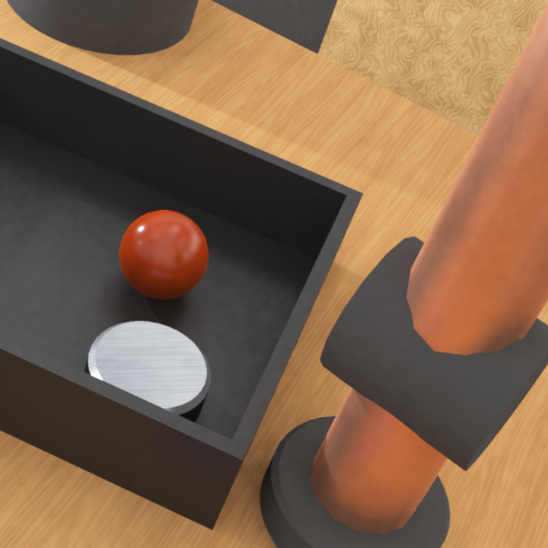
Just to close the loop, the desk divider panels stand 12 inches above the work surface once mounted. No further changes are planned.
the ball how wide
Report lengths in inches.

about 2.5 inches

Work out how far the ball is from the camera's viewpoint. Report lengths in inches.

about 32.7 inches

